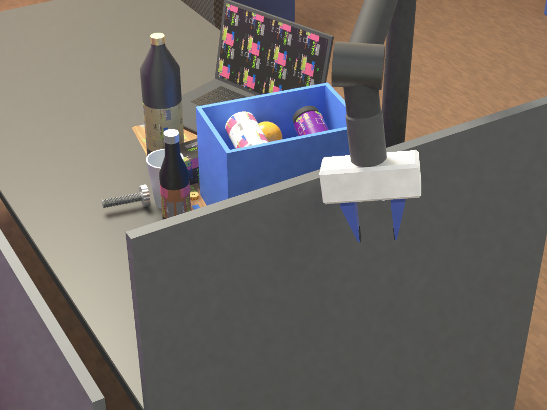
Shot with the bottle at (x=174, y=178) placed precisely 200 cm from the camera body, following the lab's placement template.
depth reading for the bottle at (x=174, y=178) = 200 cm
